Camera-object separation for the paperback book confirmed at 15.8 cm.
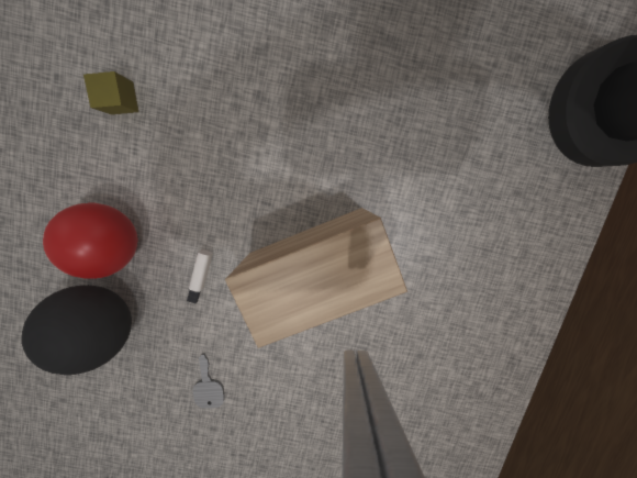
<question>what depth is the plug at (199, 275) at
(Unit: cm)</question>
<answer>roughly 24.6 cm</answer>
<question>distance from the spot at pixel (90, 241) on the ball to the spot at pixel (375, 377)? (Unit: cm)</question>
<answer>roughly 20.4 cm</answer>
